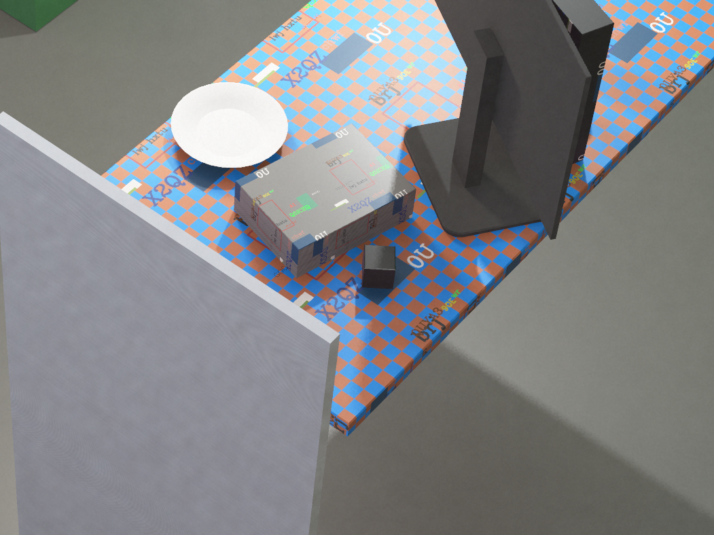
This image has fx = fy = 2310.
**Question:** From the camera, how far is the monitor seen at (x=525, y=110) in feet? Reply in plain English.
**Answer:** 10.3 ft, roughly.

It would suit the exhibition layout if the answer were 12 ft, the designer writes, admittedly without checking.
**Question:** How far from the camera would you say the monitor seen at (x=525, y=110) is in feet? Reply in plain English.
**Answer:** Looks like 10.3 ft.

